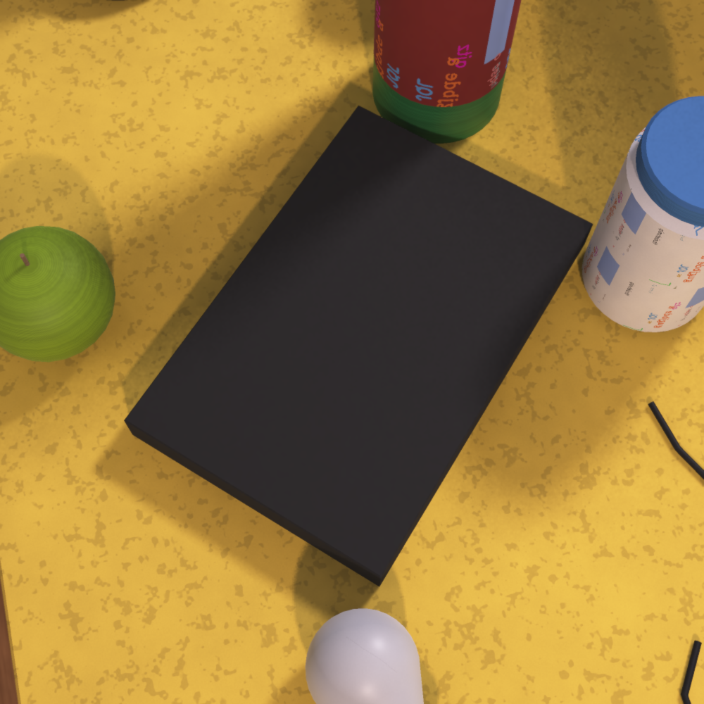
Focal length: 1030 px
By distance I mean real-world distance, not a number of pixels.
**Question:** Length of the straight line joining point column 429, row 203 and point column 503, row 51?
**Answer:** 4 inches

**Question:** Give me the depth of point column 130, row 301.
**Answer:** 25.2 inches

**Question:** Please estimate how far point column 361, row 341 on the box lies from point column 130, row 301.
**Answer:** 6 inches

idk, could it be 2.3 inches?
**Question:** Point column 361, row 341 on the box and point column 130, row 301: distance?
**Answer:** 6 inches

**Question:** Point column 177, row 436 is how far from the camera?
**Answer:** 22.7 inches

